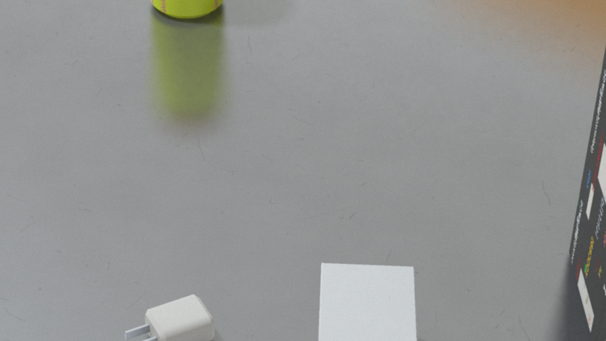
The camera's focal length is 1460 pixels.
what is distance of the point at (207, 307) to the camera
Roughly 966 mm
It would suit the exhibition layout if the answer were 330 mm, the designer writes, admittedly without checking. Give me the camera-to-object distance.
Roughly 966 mm
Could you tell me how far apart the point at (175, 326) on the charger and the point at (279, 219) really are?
Roughly 149 mm
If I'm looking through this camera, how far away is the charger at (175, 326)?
Roughly 921 mm
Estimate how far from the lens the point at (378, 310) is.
Roughly 883 mm
